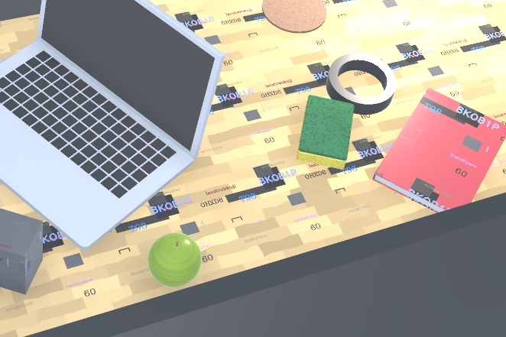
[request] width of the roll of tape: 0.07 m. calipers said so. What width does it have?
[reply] 0.07 m
